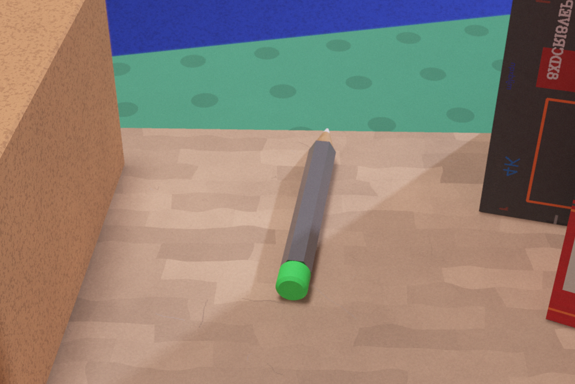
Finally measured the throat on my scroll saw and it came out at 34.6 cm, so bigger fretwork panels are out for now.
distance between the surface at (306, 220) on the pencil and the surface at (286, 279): 2.9 cm
